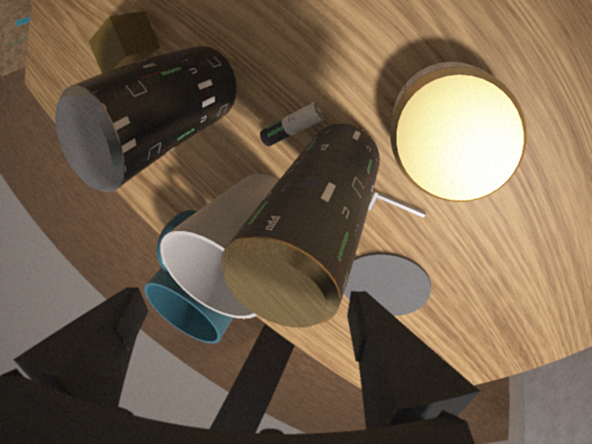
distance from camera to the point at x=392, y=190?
The point at x=392, y=190 sits about 8.4 inches away.
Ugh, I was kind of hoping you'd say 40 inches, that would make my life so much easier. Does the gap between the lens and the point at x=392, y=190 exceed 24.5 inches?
no
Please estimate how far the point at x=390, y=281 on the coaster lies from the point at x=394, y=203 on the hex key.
Straight line: 3.6 inches.
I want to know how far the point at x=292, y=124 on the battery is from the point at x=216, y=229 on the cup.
3.5 inches or so.
